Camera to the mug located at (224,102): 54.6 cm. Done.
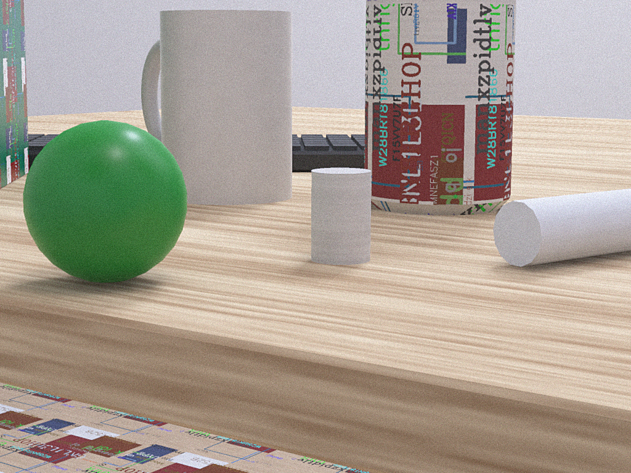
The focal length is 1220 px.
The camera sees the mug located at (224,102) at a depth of 54.6 cm.
